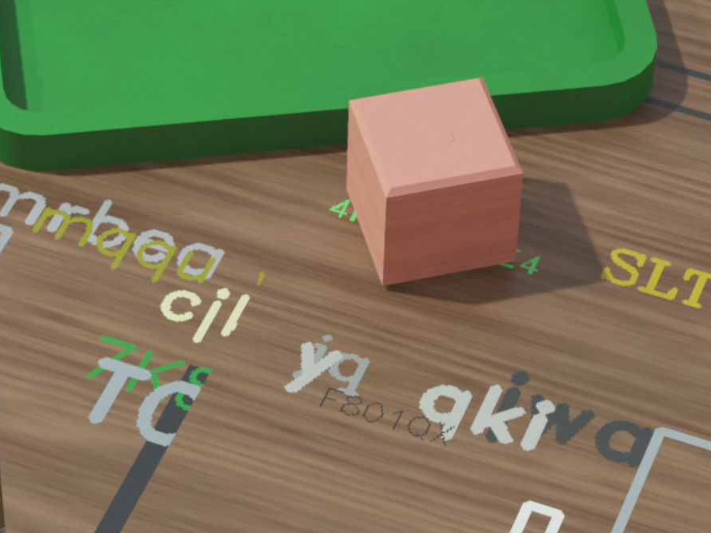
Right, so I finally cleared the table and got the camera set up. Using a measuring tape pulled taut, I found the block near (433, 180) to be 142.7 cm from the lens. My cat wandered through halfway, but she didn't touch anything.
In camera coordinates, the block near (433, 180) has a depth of 142.7 cm.
